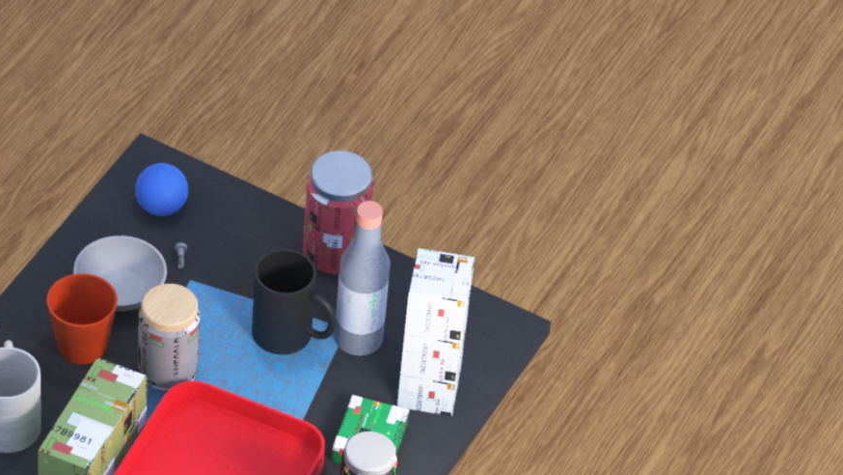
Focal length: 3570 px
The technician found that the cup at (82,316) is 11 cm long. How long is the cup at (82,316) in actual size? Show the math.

Real size ≈ 11.0 cm (your figure)
No estimate is needed, so the answer is 11.0 cm.
